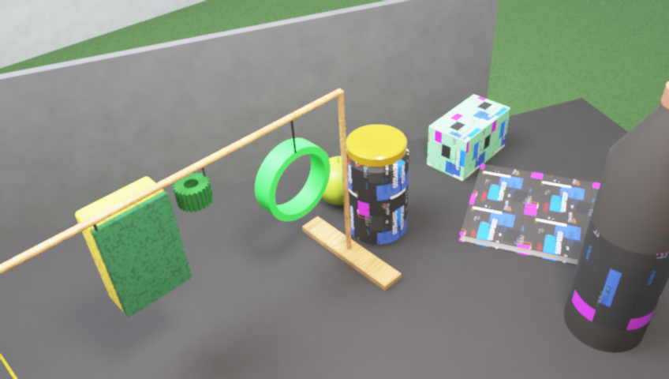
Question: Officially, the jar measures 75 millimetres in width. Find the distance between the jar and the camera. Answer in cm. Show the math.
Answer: Real size ≈ 7.5 cm (your figure)
Opposite edges: (349, 184), (407, 184)
Size in the image = 407 − 349 = 58 px
Focal length ≈ 600 px
Distance from the camera = focal length × real size ÷ size in the image = 600 × 7.5 ÷ 58 = 77.6 cm
